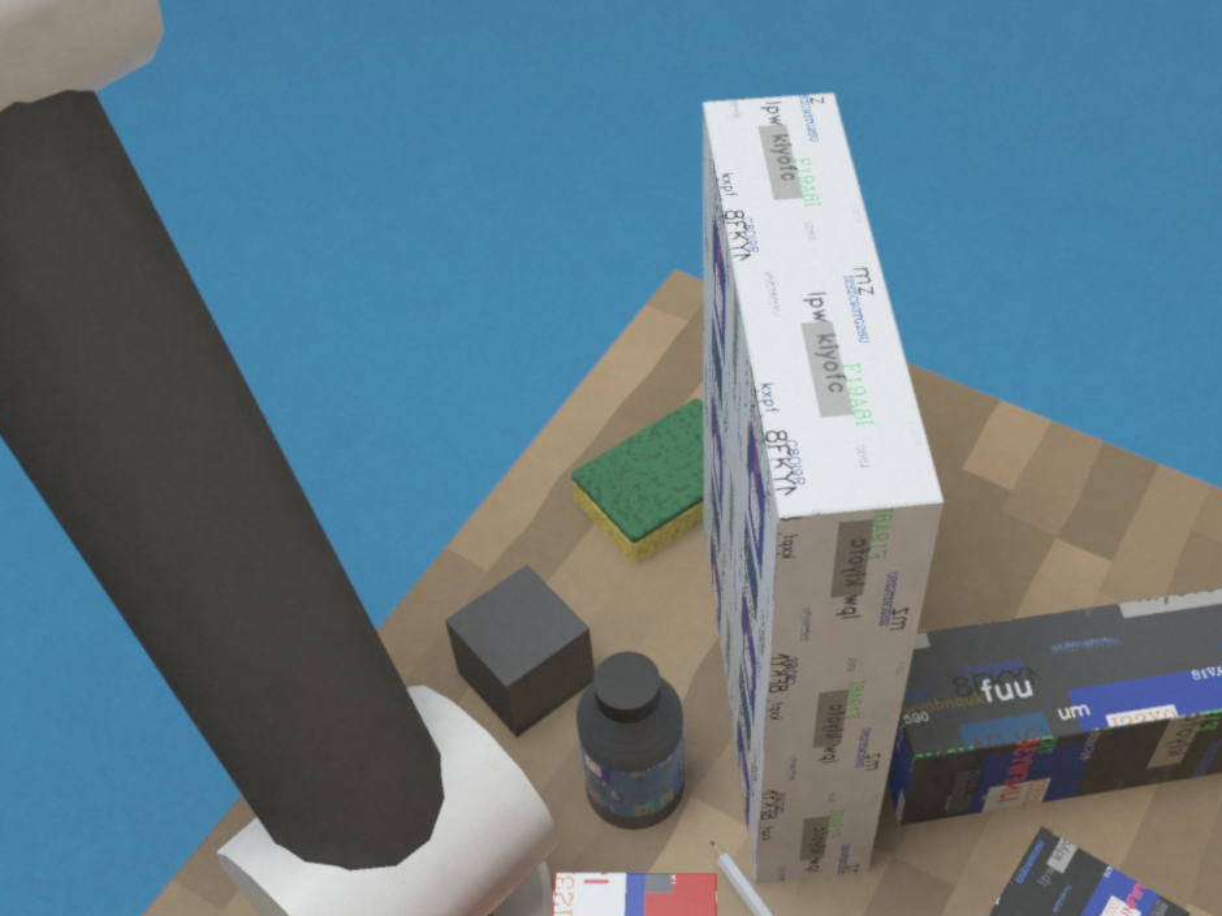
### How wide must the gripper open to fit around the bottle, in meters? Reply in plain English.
About 0.047 m.

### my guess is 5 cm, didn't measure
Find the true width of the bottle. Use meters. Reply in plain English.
0.047 m, roughly.

